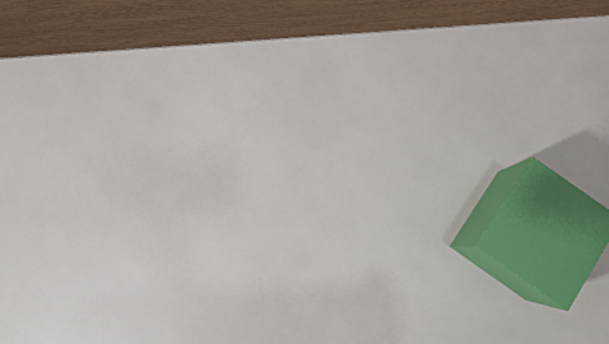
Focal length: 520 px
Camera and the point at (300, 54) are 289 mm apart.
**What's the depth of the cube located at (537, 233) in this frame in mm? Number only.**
221

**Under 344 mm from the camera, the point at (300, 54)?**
yep

